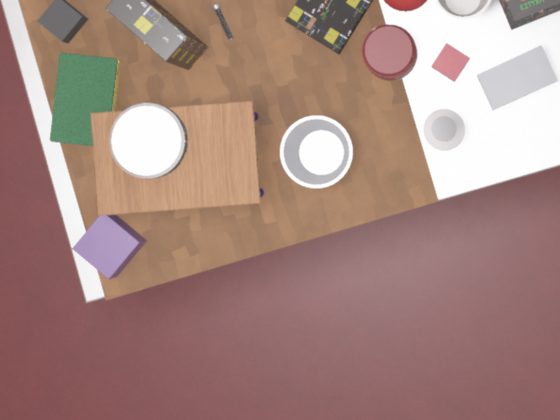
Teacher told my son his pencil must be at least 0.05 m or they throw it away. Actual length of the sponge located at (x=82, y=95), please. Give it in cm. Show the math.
Depth ≈ 227.8 cm
Edges: (80, 145), (90, 55)
Size in the image = √((90 − 80)² + (145 − 55)²) = 91 px
Focal length ≈ 1870 px
Real size = depth × size in the image / focal length = 227.8 × 91 / 1870 = 11.1 cm
